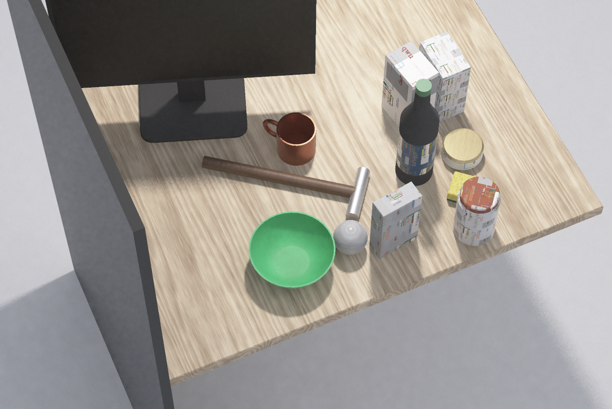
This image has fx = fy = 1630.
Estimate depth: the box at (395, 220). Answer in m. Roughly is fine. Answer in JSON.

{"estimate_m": 3.1}

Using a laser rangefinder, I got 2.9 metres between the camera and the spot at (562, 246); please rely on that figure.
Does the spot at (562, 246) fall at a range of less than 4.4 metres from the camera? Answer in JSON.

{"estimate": true}

